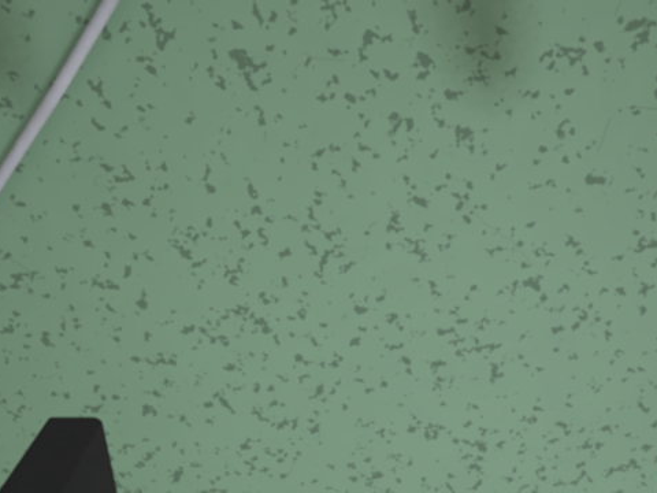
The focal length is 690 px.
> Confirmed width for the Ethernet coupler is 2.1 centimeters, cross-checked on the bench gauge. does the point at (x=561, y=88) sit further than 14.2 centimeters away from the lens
Yes
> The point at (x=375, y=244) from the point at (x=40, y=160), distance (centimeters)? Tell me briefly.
Approximately 10.2 centimeters.
